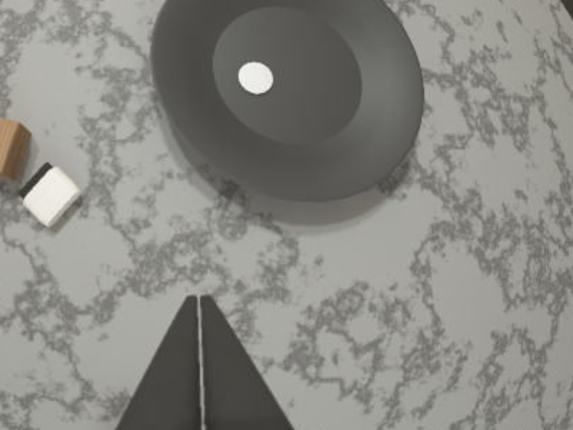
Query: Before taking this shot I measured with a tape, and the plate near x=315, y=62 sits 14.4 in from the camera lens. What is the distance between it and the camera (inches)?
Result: 14.4 in.
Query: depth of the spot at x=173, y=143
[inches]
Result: 12.8 in.
